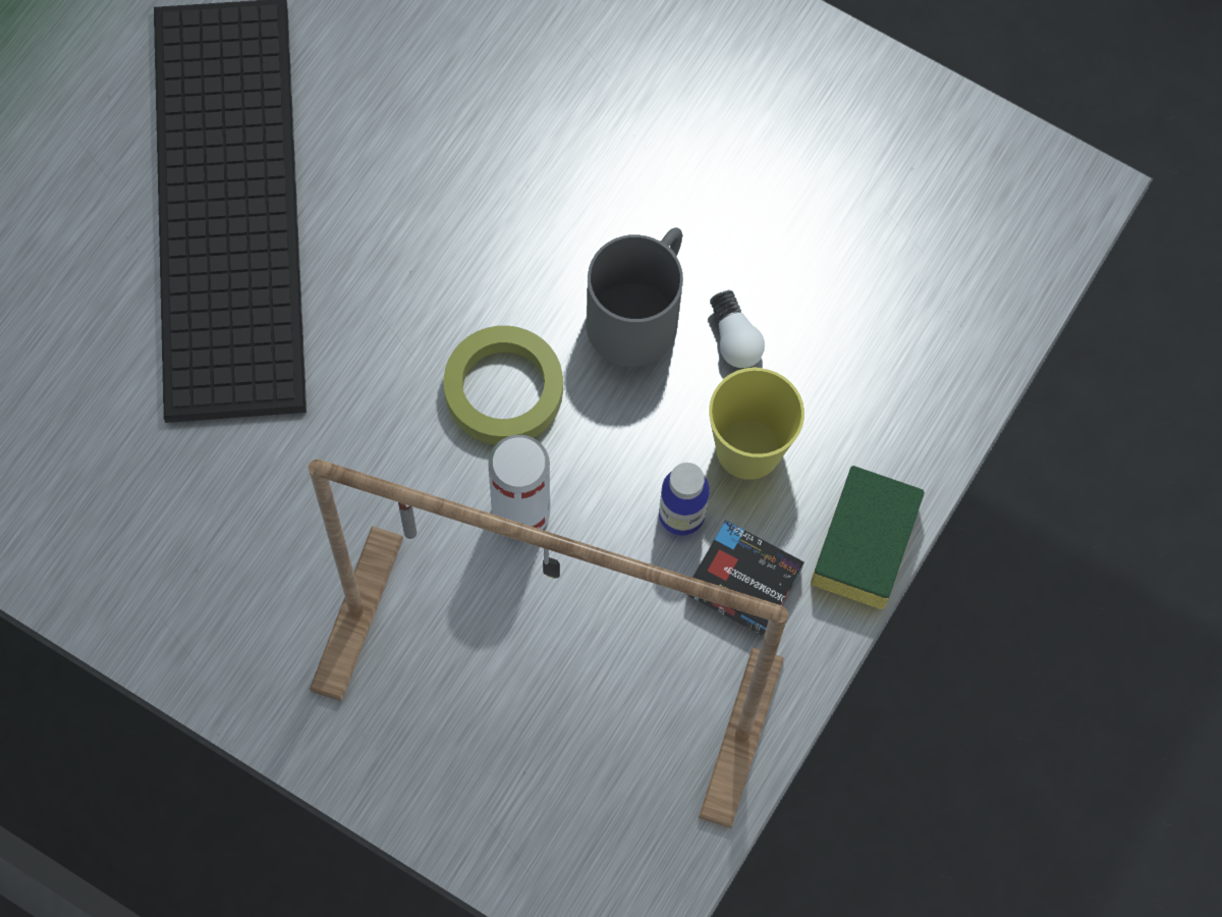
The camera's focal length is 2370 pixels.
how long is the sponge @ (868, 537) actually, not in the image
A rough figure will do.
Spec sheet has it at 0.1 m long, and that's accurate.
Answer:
0.1 m.
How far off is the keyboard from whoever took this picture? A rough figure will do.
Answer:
2 m.
